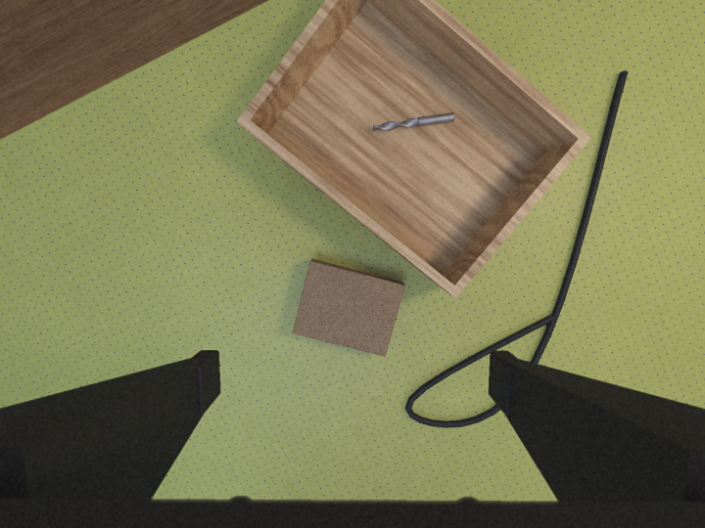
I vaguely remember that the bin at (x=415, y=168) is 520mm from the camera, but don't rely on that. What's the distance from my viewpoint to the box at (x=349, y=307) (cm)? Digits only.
32.4
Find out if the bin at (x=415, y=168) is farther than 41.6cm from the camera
no
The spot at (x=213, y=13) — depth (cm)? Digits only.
105.6
